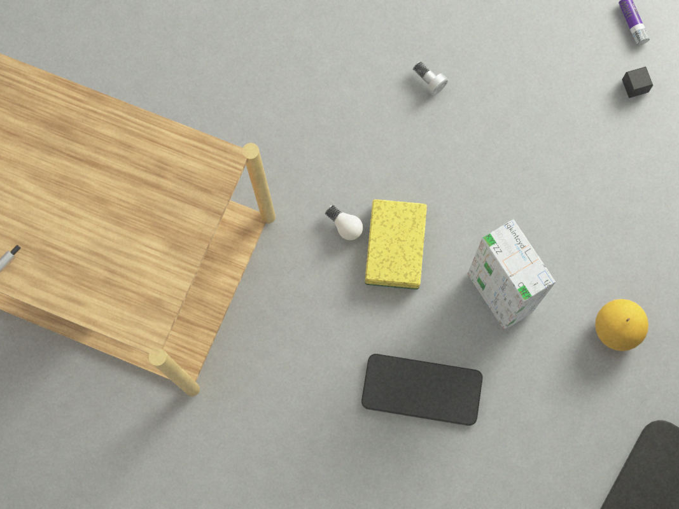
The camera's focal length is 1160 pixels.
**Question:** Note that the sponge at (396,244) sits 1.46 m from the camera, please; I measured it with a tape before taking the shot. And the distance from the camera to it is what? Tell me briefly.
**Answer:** The camera is 1.46 m from the sponge at (396,244).

